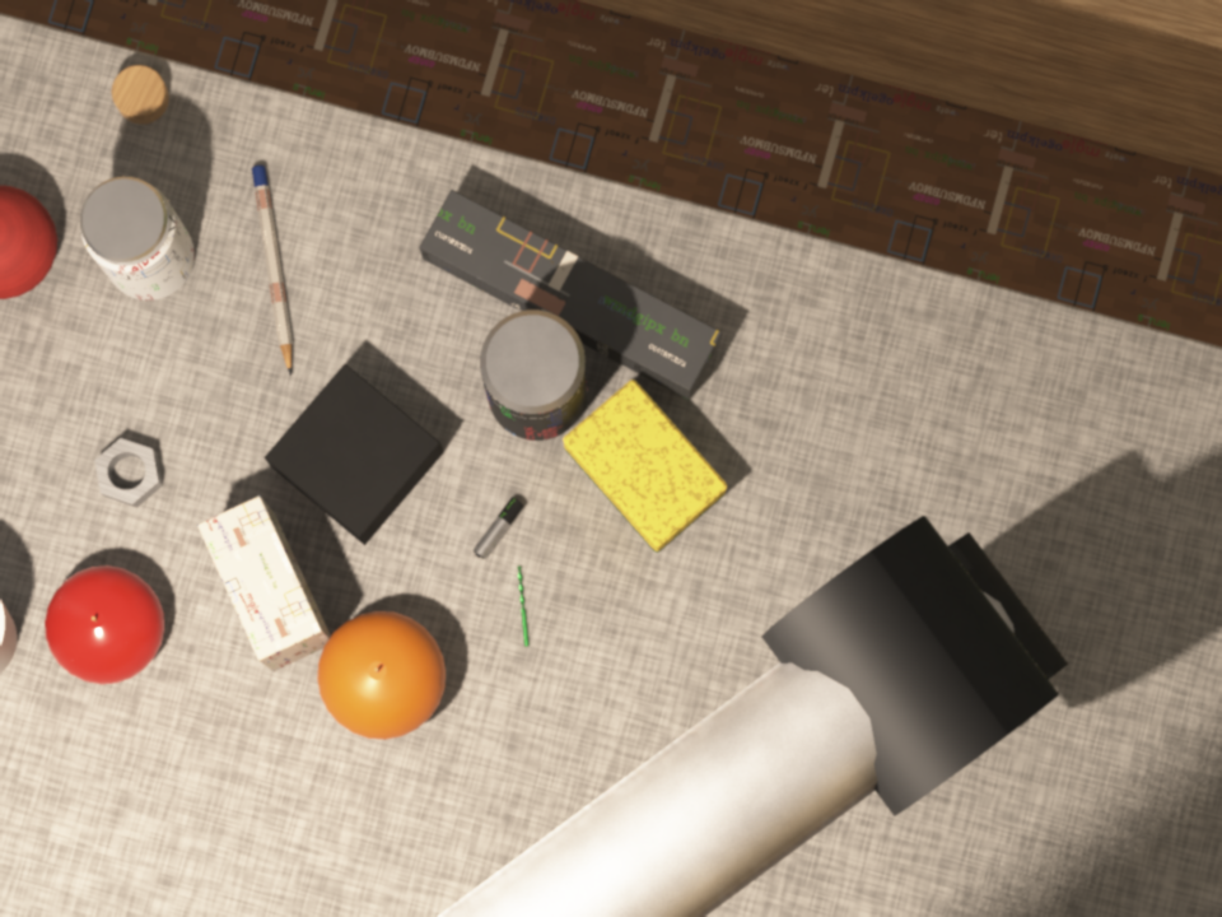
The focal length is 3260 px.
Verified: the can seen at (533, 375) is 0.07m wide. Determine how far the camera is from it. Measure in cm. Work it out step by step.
Real size ~ 7.0 cm (your figure)
Endpoints: (481, 375), (586, 375)
Size in the image = 586 - 481 = 105 px
Distance from the camera = focal length * real size / size in the image = 3260 * 7.0 / 105 = 217.3 cm
